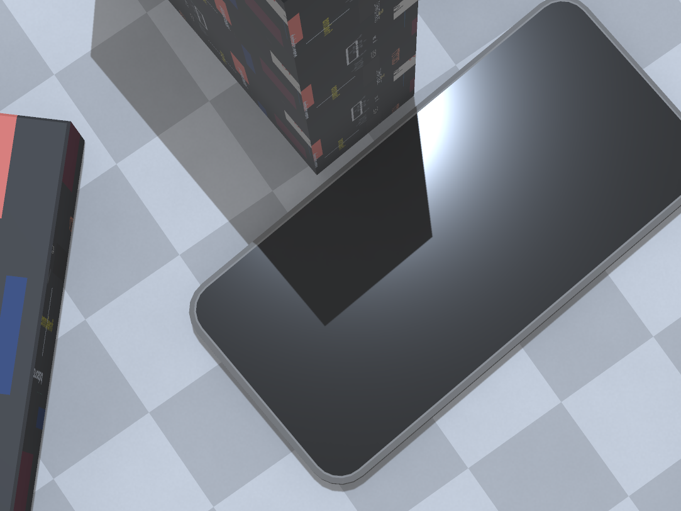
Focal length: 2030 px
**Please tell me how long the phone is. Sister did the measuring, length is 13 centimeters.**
13 centimeters

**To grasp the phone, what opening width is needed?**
6.3 centimeters

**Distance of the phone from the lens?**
51.2 centimeters

